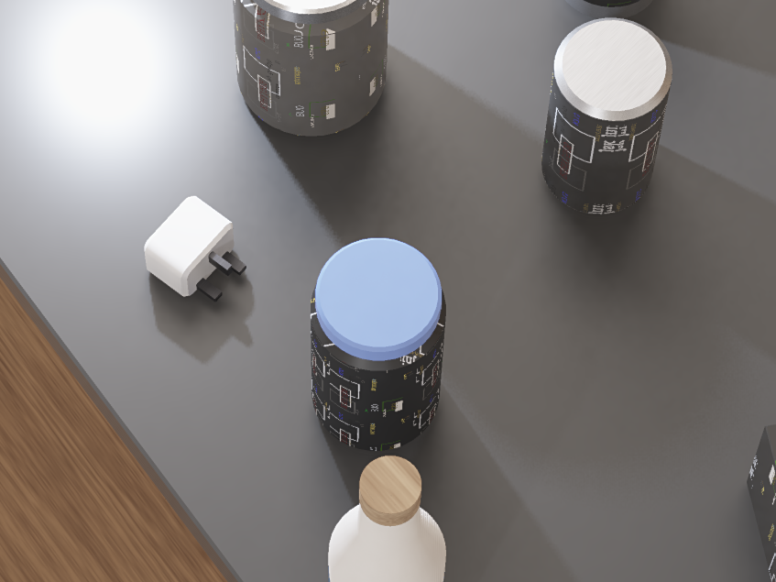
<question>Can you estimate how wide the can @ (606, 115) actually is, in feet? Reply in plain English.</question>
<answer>roughly 0.2 ft</answer>
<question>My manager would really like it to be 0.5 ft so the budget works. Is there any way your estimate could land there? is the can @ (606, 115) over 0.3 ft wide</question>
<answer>no</answer>
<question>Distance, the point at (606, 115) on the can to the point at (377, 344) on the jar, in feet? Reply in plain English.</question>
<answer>0.6 ft</answer>
